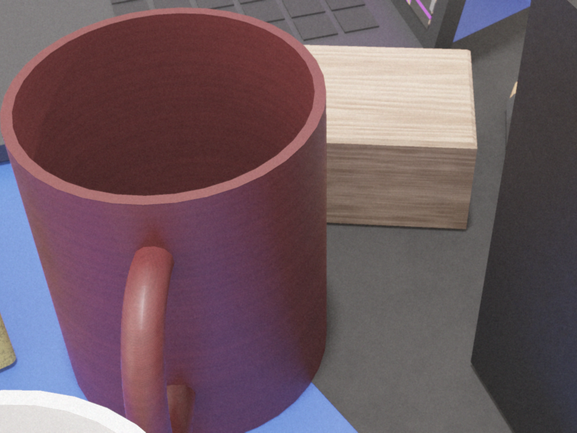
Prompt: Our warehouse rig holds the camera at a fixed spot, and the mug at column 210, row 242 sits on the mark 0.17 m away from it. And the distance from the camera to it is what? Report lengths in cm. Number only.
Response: 17

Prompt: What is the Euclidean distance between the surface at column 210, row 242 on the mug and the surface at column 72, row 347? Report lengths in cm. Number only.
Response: 5.4

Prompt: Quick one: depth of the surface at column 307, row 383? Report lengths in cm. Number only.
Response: 22

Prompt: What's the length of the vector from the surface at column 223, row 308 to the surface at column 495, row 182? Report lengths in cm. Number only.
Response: 11.6

